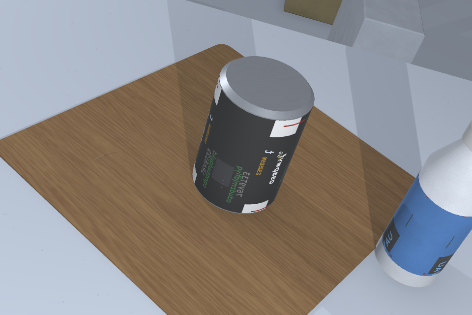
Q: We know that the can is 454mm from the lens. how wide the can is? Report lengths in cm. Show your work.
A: Distance from the camera: about 45.4 cm (as stated)
Edges: (207, 117), (293, 152)
Span in pixels = sqrt((293 - 207)^2 + (152 - 117)^2) = 93 px
Focal length: about 680 px
Physical span = distance from the camera * span in pixels / focal length = 45.4 * 93 / 680 = 6.2 cm
